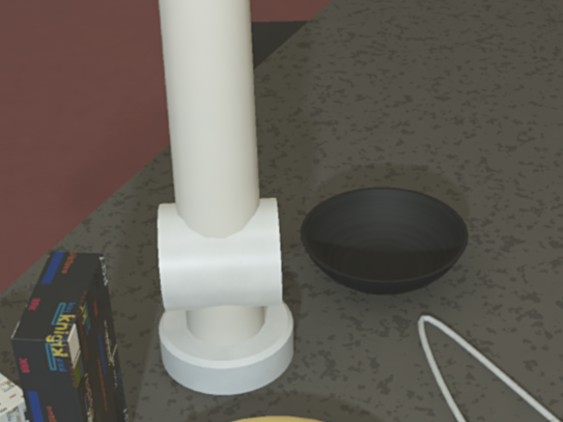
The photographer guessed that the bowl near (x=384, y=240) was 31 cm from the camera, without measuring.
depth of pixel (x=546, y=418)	84.1 cm
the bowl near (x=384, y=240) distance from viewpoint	103.6 cm
